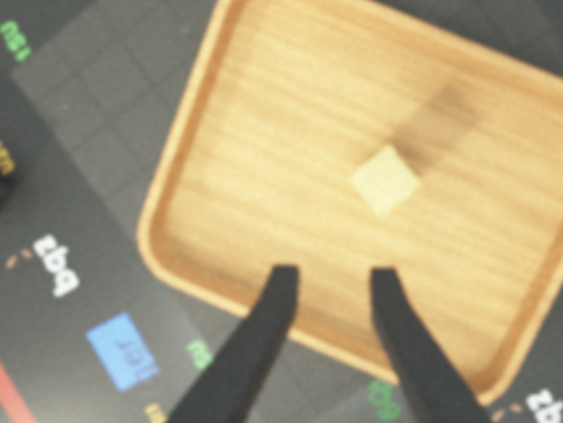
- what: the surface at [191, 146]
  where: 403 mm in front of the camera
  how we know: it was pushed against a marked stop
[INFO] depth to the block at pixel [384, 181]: 343 mm
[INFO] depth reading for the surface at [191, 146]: 403 mm
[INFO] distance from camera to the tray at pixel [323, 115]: 379 mm
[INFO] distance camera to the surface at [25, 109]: 433 mm
